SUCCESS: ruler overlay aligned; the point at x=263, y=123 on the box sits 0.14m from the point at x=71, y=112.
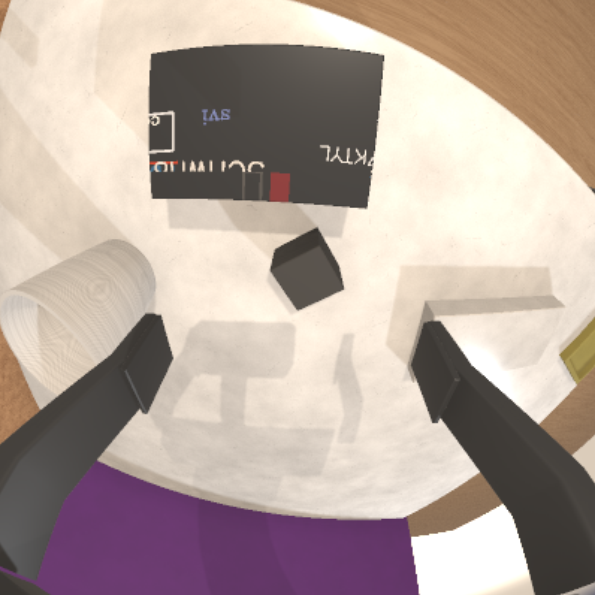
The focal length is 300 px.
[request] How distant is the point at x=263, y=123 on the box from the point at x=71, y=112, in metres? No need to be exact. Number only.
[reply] 0.14
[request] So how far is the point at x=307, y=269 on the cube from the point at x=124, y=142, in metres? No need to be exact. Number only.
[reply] 0.13
